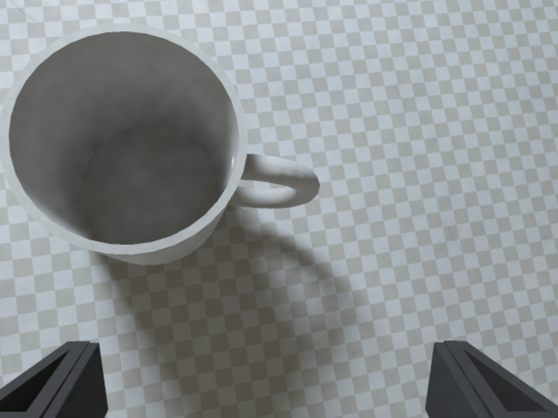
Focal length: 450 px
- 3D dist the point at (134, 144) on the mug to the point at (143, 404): 13 centimeters
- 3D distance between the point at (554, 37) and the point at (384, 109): 14 centimeters
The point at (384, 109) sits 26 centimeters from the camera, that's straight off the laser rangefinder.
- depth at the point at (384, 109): 26 centimeters
